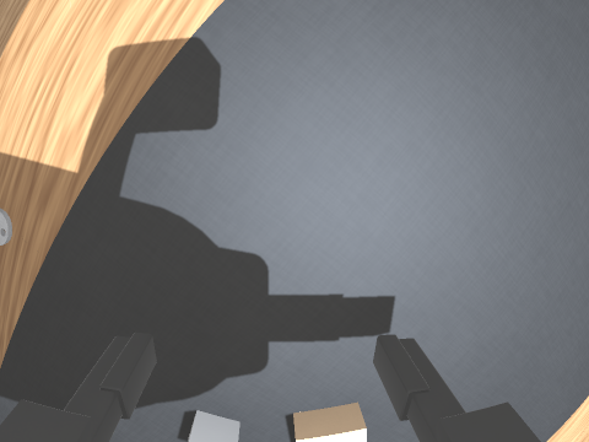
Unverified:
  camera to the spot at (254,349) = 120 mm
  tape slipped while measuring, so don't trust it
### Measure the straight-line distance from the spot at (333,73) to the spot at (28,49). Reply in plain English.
The straight-line distance between the spot at (333,73) and the spot at (28,49) is 138 mm.

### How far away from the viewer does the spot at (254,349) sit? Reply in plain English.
Relative to the camera, the spot at (254,349) sits at a depth of 142 mm.

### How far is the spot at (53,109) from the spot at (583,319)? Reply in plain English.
The Euclidean distance from the spot at (53,109) to the spot at (583,319) measures 315 mm.

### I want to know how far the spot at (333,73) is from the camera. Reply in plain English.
Seen from the camera, the spot at (333,73) lies at a depth of 122 mm.

